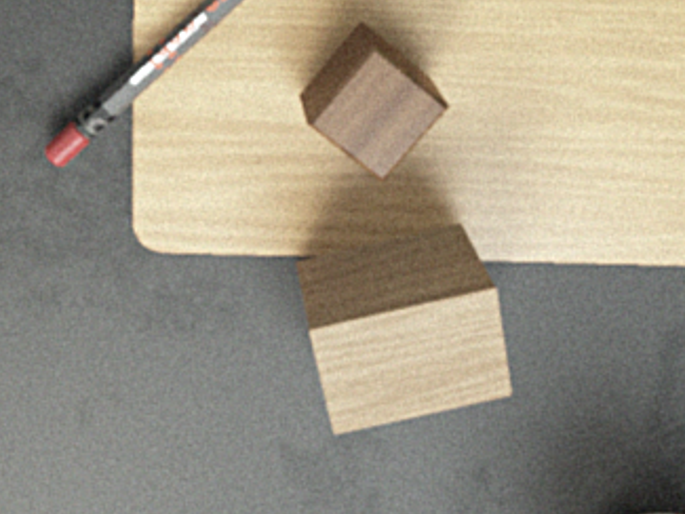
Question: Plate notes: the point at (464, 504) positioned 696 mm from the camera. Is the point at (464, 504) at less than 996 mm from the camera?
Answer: Yes

